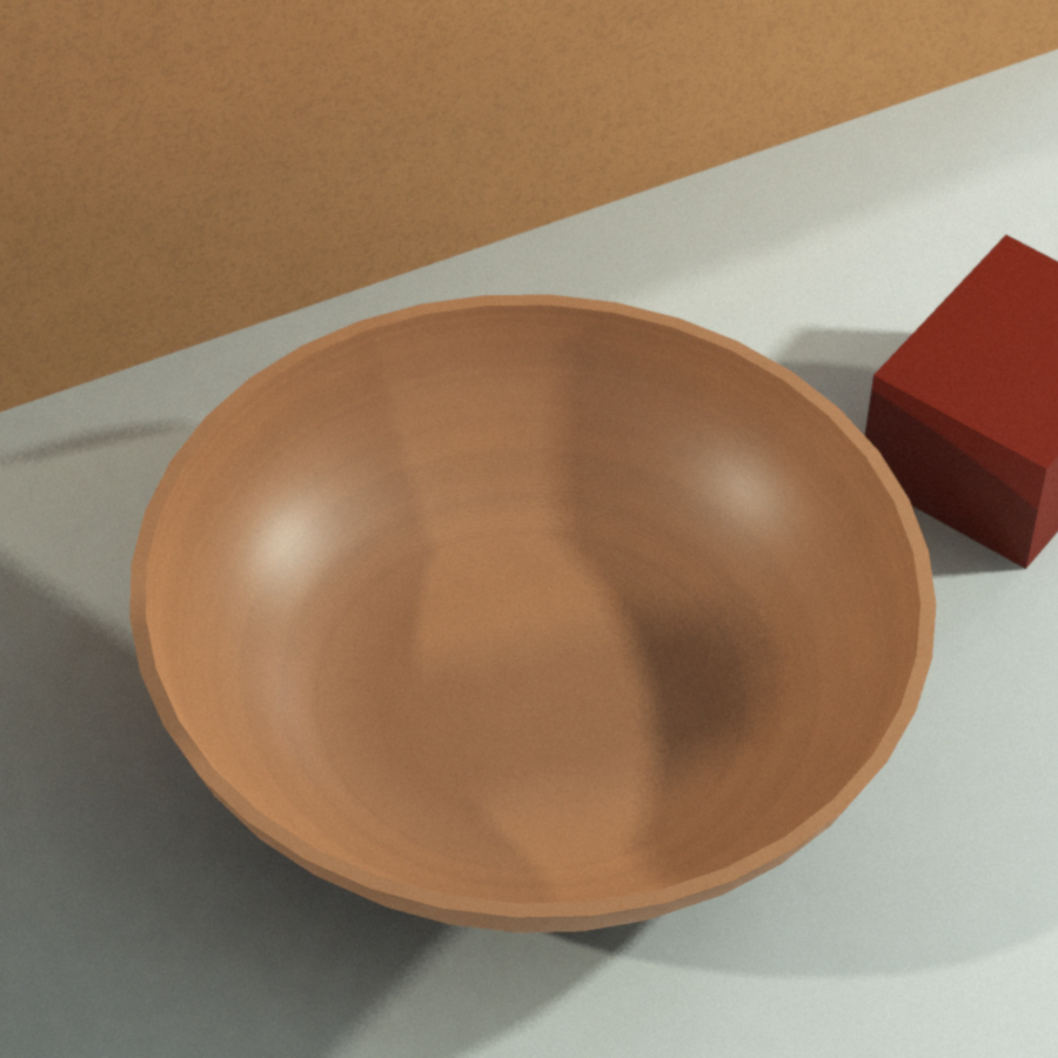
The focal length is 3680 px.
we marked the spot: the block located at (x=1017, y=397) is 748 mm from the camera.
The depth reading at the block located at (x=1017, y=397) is 748 mm.
